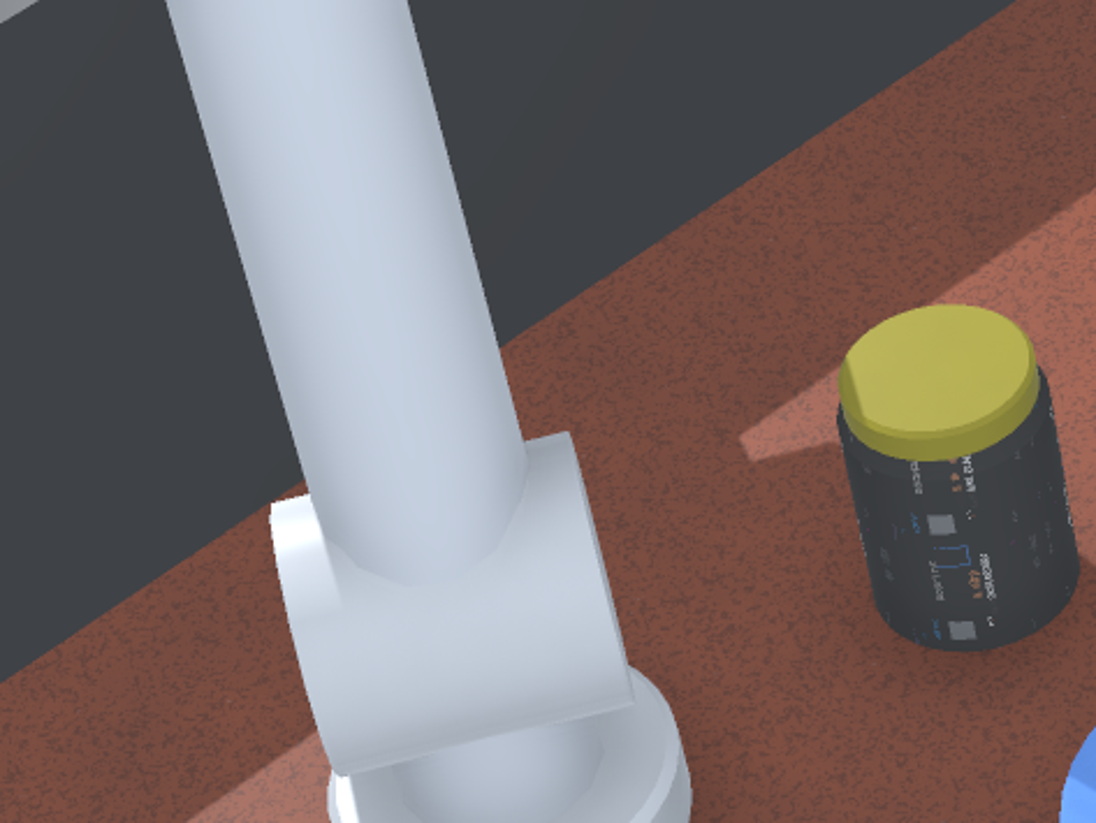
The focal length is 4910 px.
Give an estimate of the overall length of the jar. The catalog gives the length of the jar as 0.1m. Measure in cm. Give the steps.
True size ≈ 10.0 cm (from the question)
No estimate is needed, so the answer is 10.0 cm.
